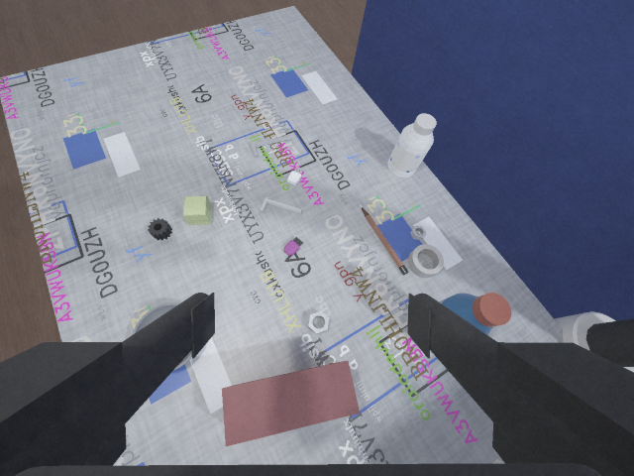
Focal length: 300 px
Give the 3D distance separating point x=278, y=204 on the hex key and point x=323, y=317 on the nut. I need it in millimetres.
approx 187 millimetres
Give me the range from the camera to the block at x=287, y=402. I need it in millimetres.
Looks like 306 millimetres.
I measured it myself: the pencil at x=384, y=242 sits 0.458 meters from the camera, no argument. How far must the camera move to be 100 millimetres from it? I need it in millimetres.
Going by the figure you gave, it's 358 millimetres.
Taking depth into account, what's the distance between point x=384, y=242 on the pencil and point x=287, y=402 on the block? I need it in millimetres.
259 millimetres
